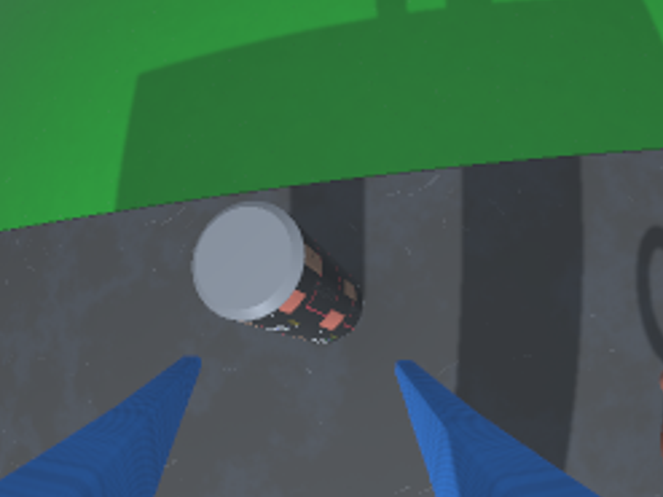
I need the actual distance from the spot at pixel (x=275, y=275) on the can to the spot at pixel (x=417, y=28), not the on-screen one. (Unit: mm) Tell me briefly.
Around 1194 mm.

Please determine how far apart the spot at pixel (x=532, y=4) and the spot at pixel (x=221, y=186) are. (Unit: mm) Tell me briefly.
That's roughly 995 mm.

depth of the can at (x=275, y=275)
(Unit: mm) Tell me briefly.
Maybe 191 mm.

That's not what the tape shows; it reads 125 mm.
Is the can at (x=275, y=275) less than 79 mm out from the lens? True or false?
False

